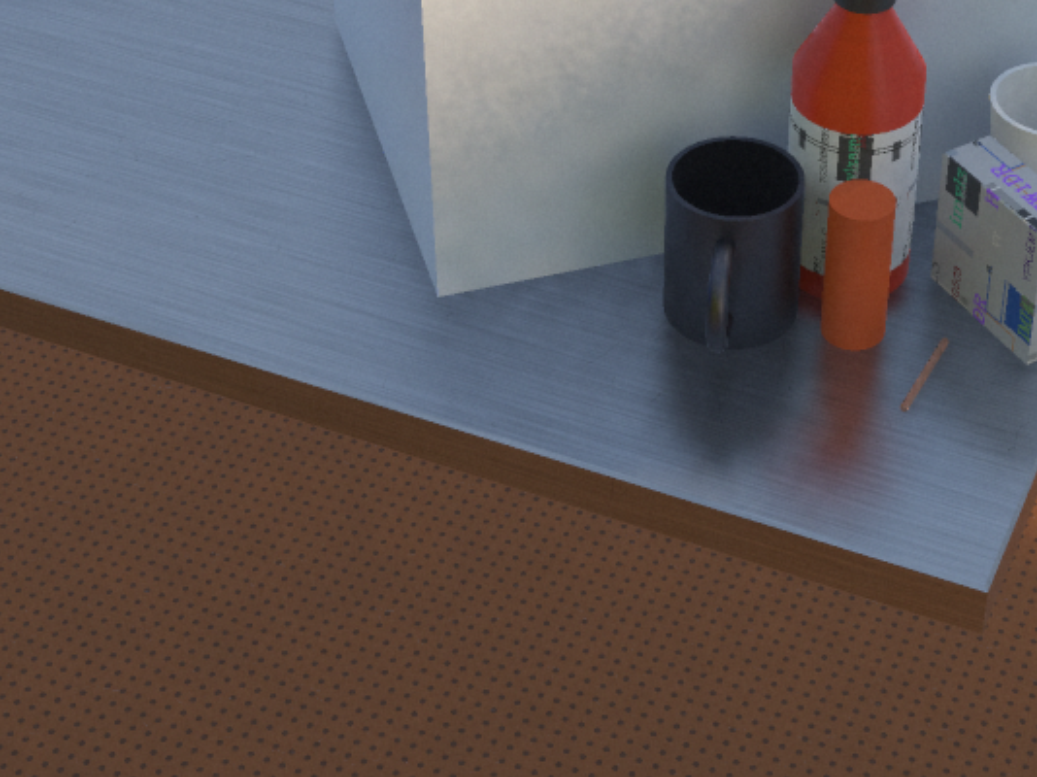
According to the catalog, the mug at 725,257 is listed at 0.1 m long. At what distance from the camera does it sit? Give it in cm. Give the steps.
True size = 10.0 cm (as stated)
Opposite edges: (735, 136), (735, 348)
Apparent size = 348 - 136 = 212 px
Focal length ~ 2300 px
Depth = focal length * true size / apparent size = 2300 * 10.0 / 212 = 108.5 cm
